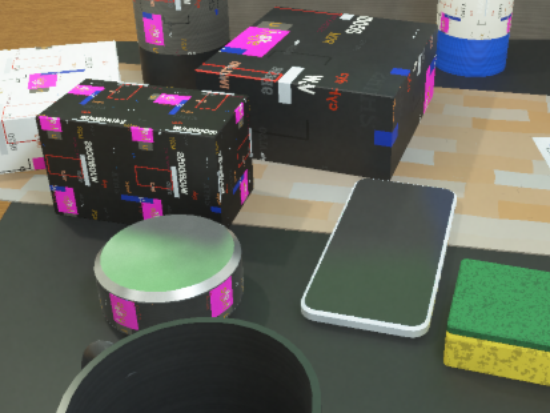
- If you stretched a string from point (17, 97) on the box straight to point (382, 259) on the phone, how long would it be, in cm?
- 32.6 centimetres
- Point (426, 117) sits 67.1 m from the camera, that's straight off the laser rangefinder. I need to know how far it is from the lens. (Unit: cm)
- About 67.1 centimetres, going by the photo. Is 67.1 m a typo?
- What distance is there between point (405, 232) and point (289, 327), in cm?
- 11.2 centimetres
